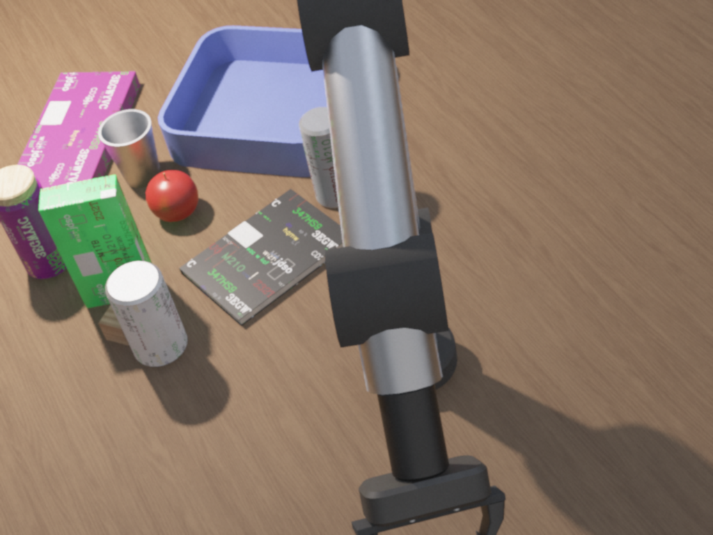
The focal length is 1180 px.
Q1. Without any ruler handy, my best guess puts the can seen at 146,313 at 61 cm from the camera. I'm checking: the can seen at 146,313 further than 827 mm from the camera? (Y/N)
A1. Y

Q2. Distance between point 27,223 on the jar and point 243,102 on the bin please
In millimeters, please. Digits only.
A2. 395

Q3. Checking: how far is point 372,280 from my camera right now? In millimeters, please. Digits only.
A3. 828

